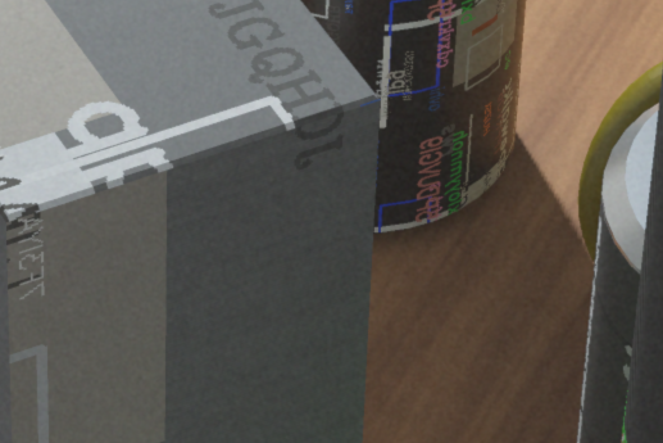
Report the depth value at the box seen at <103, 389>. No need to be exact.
72 cm
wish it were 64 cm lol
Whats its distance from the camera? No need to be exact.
72 cm
